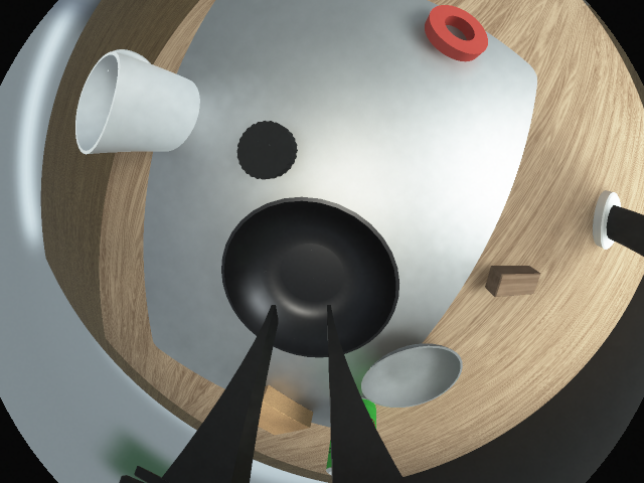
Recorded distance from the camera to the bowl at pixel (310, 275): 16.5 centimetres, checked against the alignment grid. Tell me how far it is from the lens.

16.5 centimetres.

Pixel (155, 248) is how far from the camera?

18.6 centimetres.

